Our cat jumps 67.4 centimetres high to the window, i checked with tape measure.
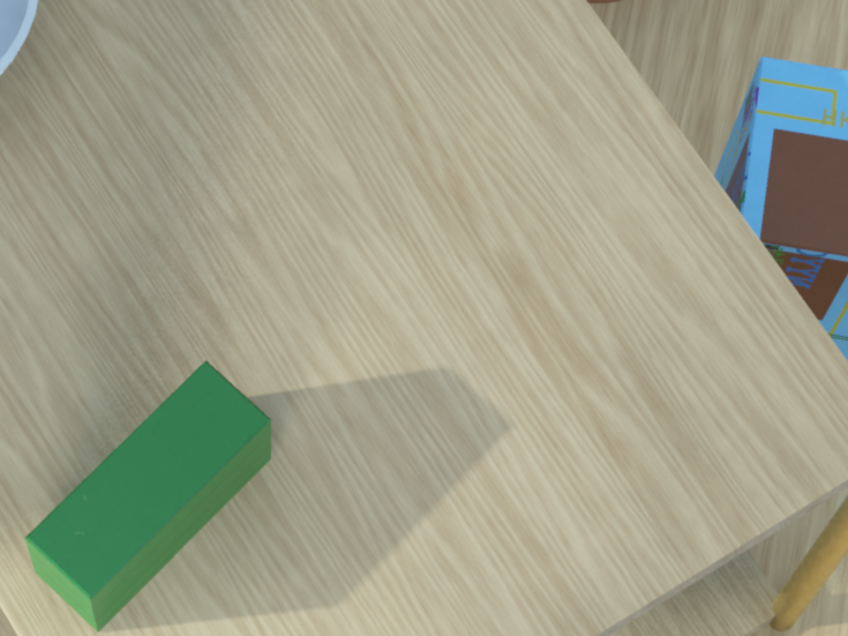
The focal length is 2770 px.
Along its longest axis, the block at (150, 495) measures 8.5 centimetres.
